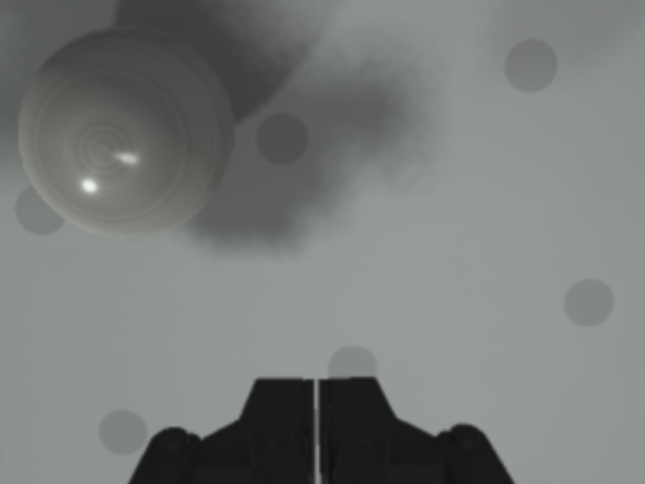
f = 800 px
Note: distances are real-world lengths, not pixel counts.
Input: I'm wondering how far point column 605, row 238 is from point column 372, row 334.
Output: They're about 0.06 metres apart.
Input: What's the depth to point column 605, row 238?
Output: About 0.193 metres from the camera.
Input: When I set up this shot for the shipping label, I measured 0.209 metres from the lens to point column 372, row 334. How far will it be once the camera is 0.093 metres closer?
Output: That would be 0.116 metres.
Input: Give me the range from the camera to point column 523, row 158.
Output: 0.196 metres from the camera.
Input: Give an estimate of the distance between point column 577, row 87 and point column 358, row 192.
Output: I get 0.059 metres.
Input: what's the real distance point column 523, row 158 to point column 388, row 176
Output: Straight line: 0.033 metres.
